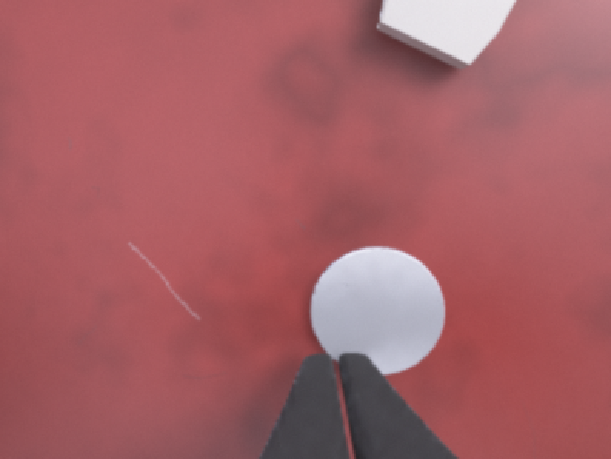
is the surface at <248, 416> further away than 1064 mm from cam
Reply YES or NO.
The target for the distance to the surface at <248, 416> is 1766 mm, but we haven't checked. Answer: NO
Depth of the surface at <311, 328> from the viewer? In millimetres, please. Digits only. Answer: 101
